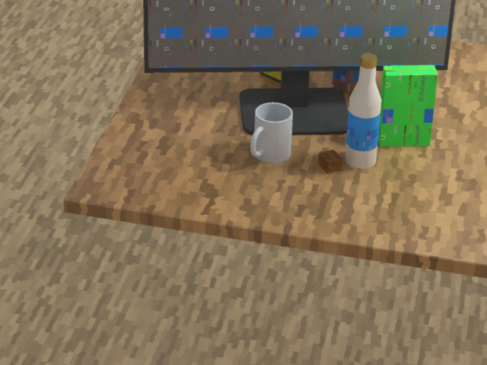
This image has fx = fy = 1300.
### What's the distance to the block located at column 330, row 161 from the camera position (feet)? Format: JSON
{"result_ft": 8.2}

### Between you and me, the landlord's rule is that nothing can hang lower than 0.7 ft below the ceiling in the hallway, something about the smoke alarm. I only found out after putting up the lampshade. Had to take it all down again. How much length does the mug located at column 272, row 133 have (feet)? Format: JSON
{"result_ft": 0.4}

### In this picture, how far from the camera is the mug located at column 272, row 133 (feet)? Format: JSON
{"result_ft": 8.2}

